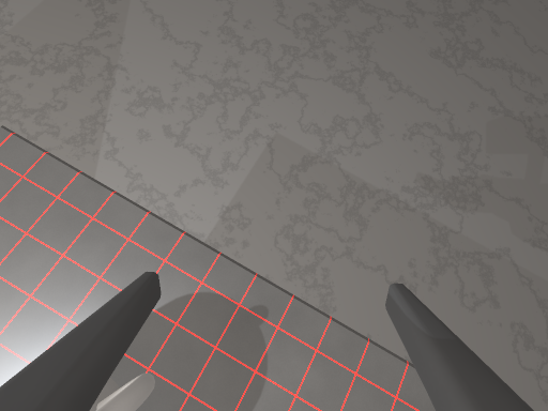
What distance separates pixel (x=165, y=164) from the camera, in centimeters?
90 centimetres
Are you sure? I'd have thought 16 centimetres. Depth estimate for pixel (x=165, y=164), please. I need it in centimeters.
90 centimetres
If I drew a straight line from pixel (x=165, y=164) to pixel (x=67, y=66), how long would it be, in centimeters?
49 centimetres
